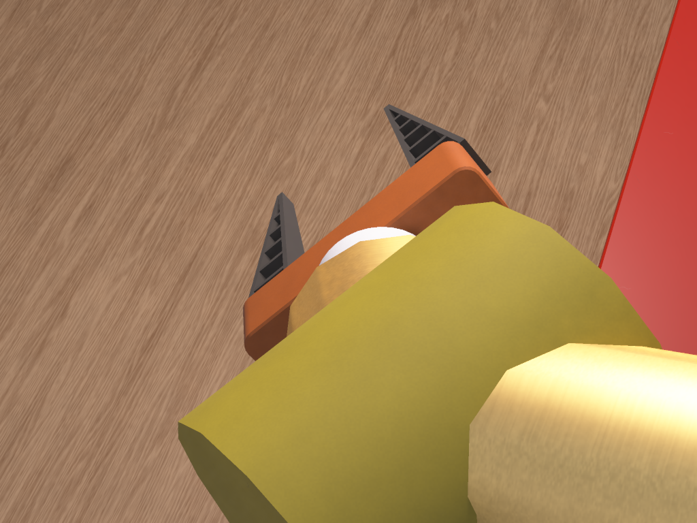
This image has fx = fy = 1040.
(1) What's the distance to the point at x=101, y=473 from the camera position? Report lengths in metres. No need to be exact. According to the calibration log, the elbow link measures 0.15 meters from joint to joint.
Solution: 1.75 meters.
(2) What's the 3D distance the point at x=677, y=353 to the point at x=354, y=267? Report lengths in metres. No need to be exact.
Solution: 0.11 meters.
